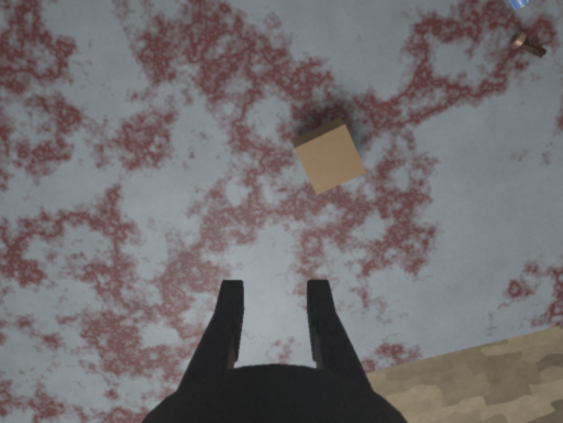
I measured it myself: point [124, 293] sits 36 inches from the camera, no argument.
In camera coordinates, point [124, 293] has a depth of 36 inches.
